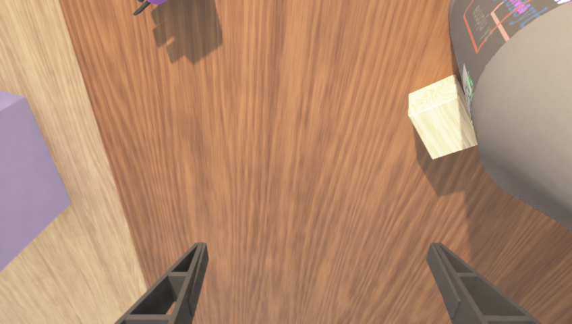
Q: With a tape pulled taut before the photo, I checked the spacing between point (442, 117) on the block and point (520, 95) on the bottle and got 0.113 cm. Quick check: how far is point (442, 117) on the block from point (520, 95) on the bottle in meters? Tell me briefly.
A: Roughly 0.113 m. The 0.113 cm figure must have the wrong number or unit.
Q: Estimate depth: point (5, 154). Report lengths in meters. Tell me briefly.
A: I'd estimate 1.541 m.
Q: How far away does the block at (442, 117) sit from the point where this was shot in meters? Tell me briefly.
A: 0.197 m or so.
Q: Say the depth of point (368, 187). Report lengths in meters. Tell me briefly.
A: Roughly 0.277 m from the viewpoint.
